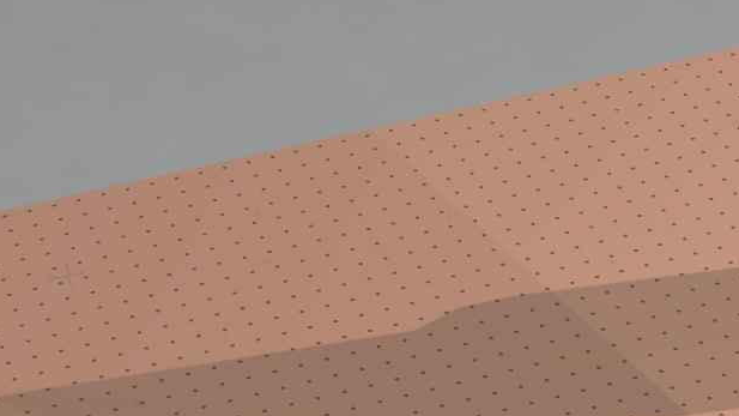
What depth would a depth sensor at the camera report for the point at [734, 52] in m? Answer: 1.57 meters.
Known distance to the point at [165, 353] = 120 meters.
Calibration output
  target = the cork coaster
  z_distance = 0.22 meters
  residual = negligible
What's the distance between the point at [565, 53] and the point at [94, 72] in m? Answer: 0.44 meters.
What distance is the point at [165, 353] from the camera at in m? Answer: Roughly 1.39 meters. The 120 meters figure must have the wrong number or unit.
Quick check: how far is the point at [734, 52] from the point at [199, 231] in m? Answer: 0.31 meters.
